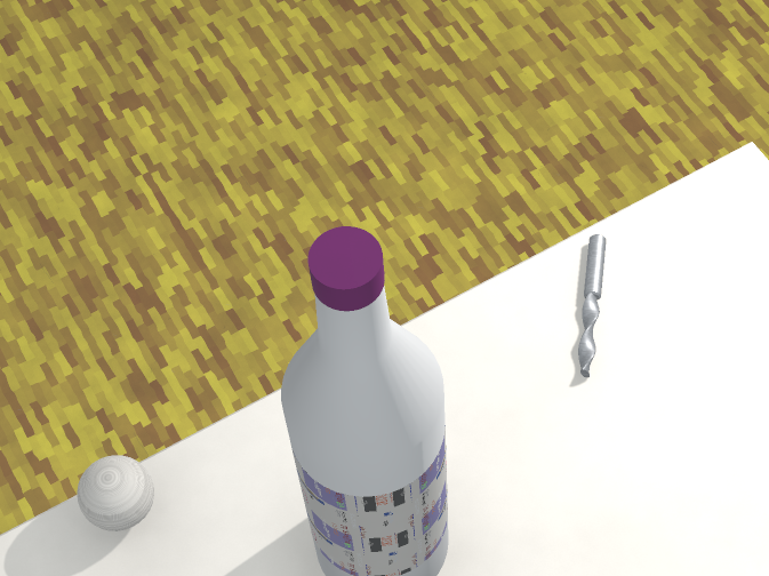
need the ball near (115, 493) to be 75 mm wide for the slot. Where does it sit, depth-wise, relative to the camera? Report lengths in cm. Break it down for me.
True size ≈ 4.1 cm
Opposite edges: (78, 493), (153, 493)
Size in pixels = 153 - 78 = 75 px
Focal length ≈ 1520 px
Distance from the camera = focal length * true size / size in pixels = 1520 * 4.1 / 75 = 83.1 cm
